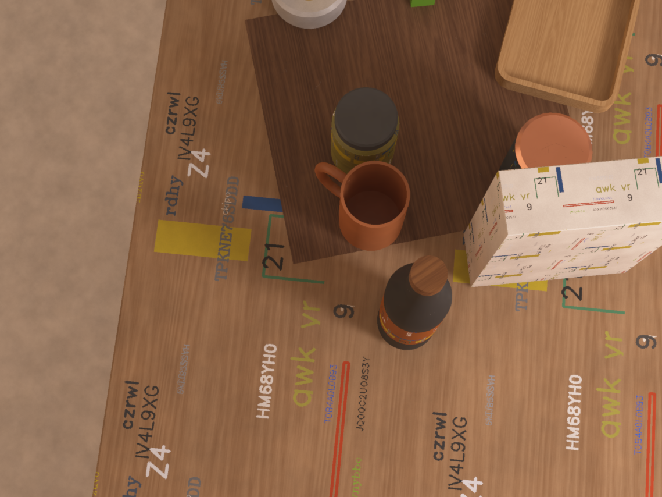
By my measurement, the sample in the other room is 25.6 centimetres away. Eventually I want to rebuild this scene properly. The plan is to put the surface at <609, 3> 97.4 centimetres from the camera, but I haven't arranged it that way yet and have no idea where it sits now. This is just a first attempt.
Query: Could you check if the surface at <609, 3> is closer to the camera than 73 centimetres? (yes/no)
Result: no
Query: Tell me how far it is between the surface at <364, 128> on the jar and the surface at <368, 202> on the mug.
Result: 11.1 centimetres
